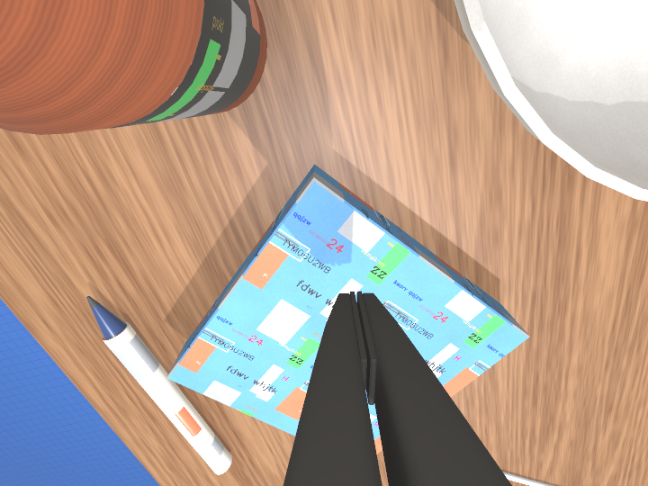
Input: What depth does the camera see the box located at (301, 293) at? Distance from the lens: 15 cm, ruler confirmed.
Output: The z-distance from the camera to the box located at (301, 293) is 15 cm.
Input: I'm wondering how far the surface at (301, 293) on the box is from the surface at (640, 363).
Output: The direct distance between the surface at (301, 293) on the box and the surface at (640, 363) works out to 25 cm.
